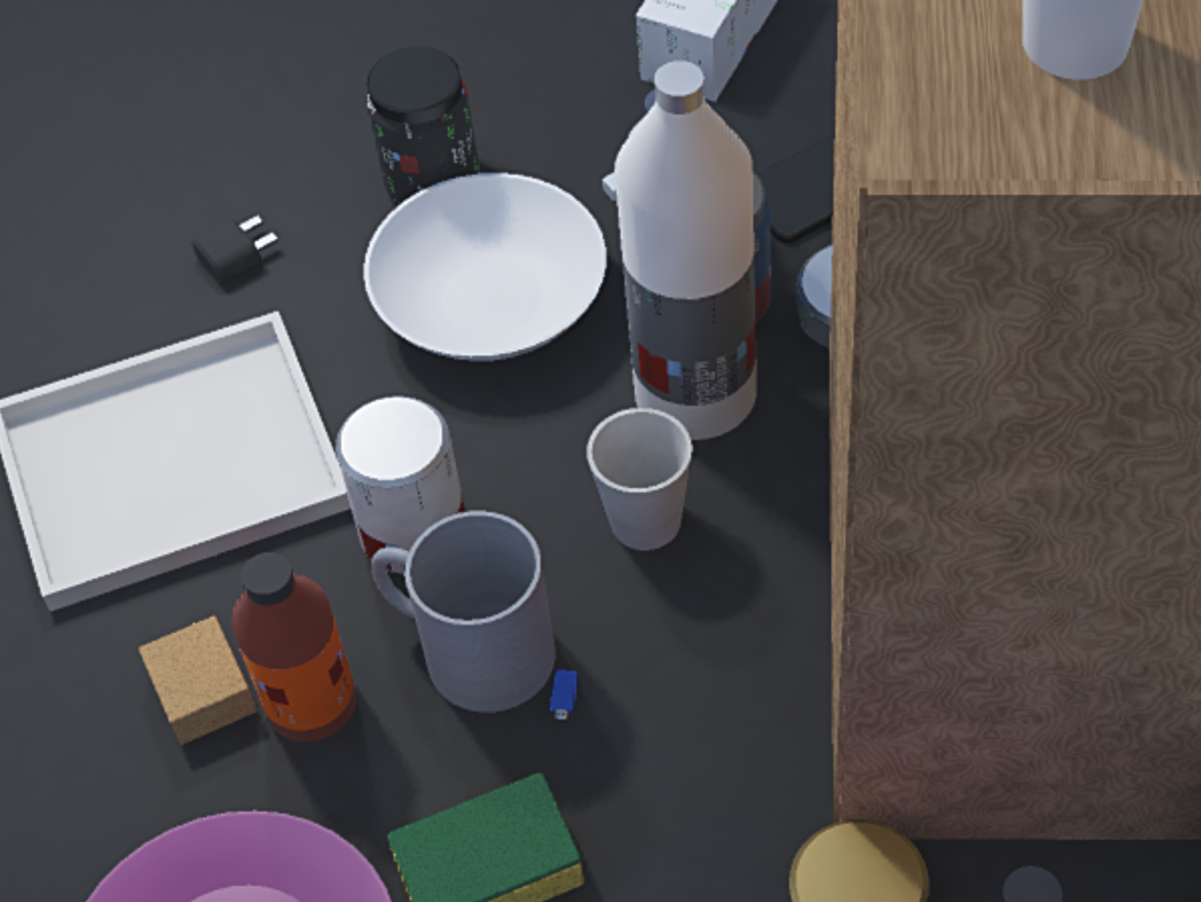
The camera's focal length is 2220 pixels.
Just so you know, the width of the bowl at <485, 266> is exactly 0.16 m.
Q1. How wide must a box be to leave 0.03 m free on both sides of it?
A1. 0.22 m

